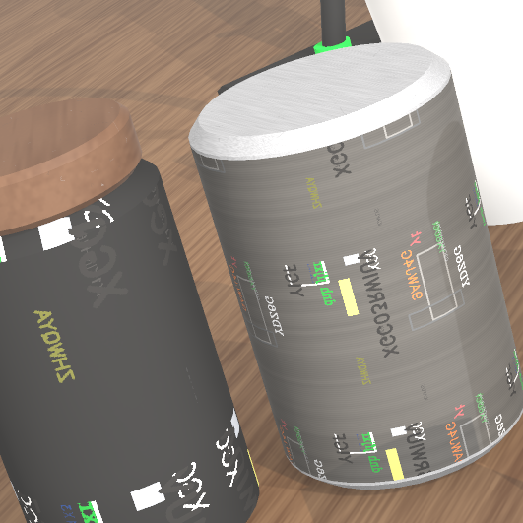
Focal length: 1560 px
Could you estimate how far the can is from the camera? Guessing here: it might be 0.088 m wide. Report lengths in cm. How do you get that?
True size ~ 7.2 cm
Edge pixels: (238, 301), (489, 238)
Size in the image = sqrt((489 - 238)**2 + (301 - 238)**2) = 259 px
Depth = focal length * true size / size in the image = 1560 * 7.2 / 259 = 43.4 cm
